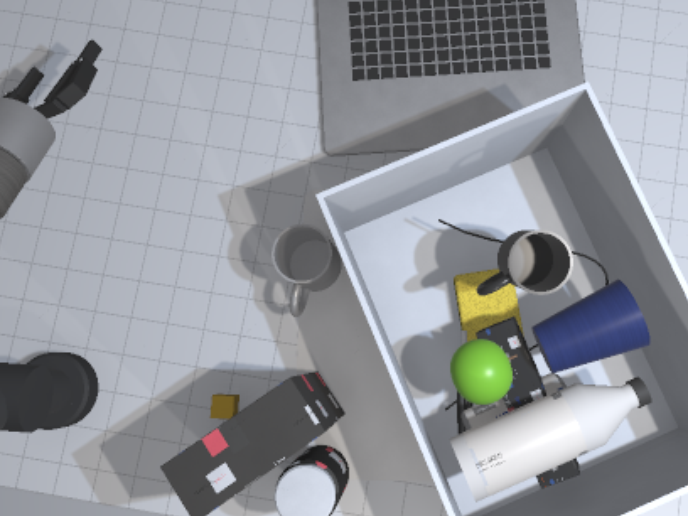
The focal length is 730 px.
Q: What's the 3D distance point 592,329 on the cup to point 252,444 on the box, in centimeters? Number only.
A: 36
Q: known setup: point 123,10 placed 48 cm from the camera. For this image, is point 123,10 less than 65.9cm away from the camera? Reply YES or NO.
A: YES
